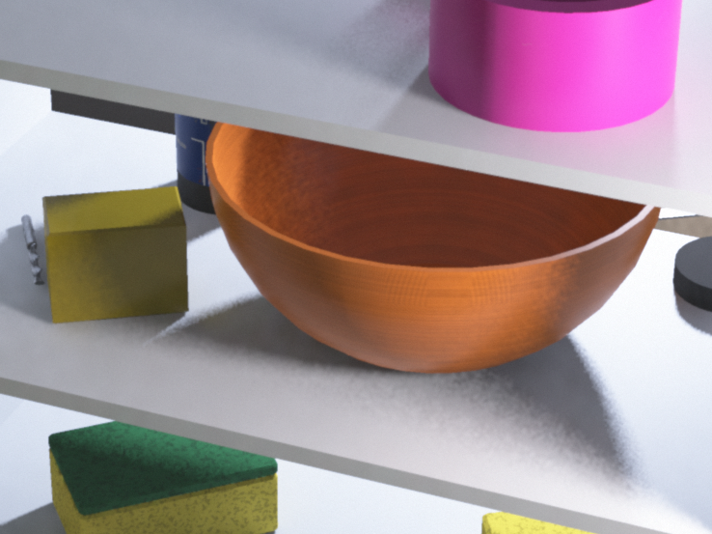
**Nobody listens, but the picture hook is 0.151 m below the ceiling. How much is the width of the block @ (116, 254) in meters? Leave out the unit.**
0.06

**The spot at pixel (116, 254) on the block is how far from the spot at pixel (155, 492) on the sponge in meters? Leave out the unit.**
0.144

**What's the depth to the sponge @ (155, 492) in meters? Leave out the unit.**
1.058

